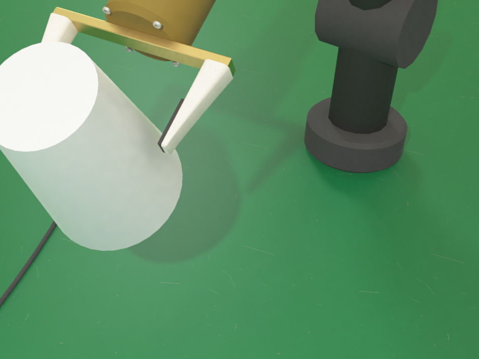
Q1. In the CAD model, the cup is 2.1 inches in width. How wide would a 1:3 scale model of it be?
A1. 0.7 inches.

